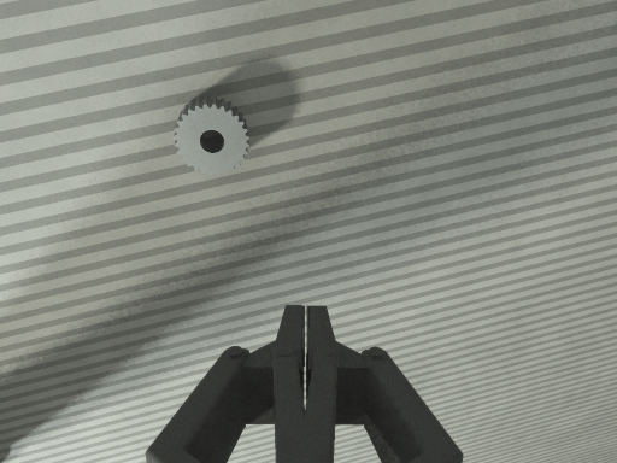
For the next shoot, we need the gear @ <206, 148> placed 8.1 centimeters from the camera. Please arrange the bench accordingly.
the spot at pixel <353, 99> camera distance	21.6 centimeters
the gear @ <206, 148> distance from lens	20.3 centimeters
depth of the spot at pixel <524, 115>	24.1 centimeters
